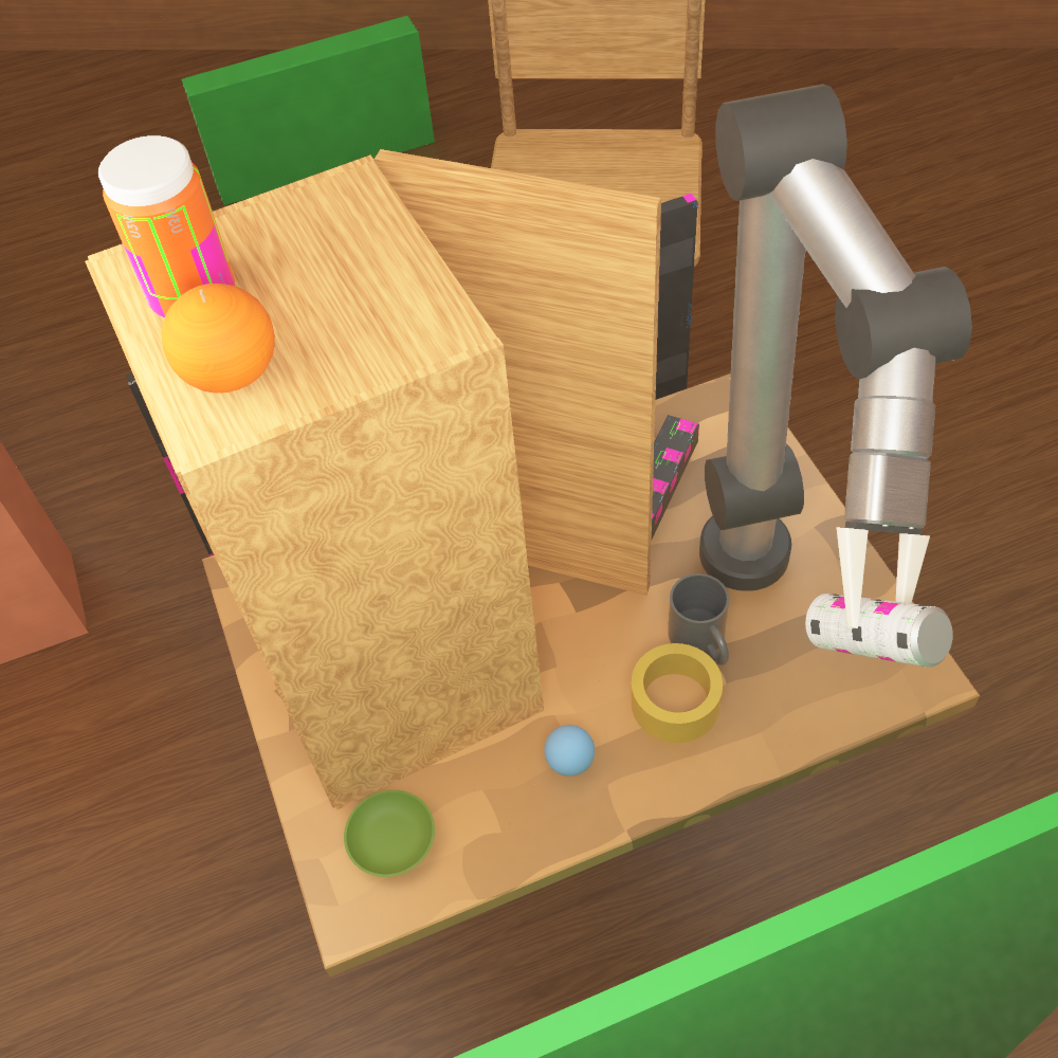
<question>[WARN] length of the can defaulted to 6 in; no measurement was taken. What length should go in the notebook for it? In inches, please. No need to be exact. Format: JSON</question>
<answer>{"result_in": 5}</answer>
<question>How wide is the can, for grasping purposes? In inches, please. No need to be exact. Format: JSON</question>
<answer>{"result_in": 2}</answer>
